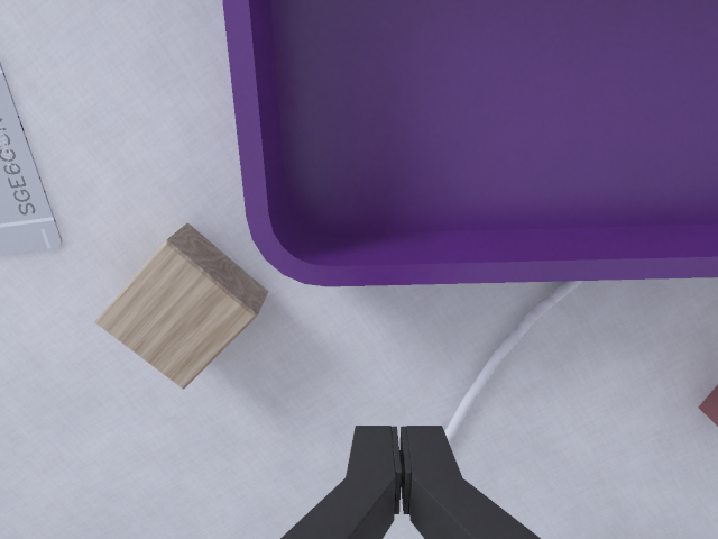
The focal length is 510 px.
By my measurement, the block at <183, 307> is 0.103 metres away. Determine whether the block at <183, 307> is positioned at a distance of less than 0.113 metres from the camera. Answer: Yes.
